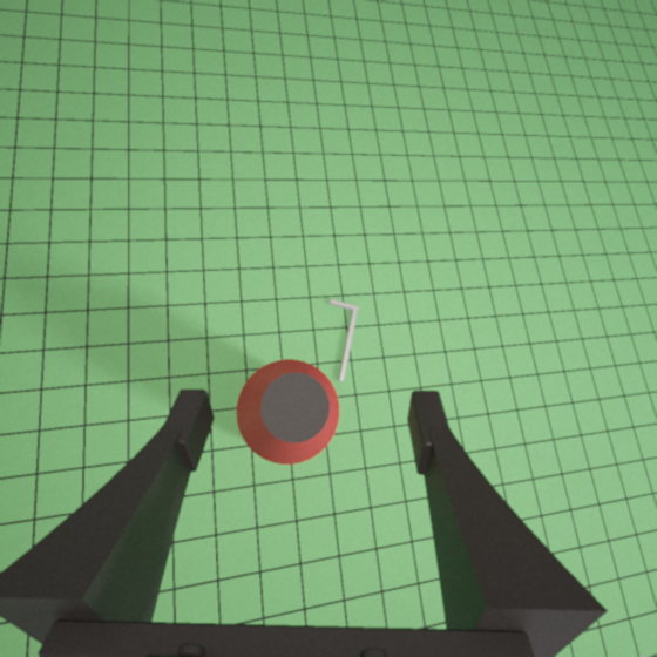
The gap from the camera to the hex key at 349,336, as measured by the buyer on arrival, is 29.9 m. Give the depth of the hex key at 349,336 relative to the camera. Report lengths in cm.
I think there's been a mix-up: it looks like 29.9 centimeters, not 29.9 m.
